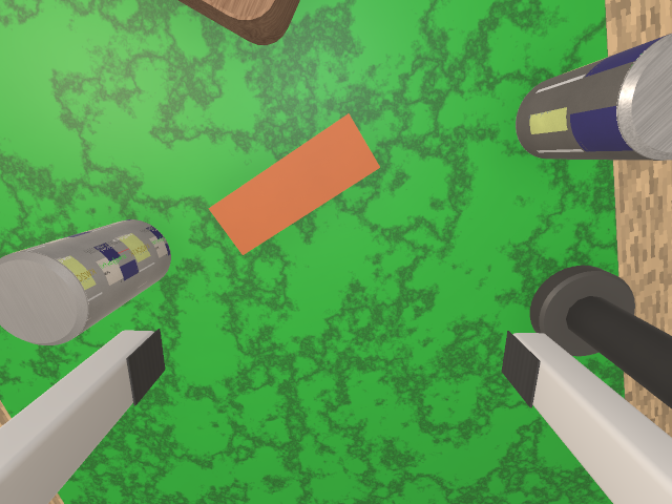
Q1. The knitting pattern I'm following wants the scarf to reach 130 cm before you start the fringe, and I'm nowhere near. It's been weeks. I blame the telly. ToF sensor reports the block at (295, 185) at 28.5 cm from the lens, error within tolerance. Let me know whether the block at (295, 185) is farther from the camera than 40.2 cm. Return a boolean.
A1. false

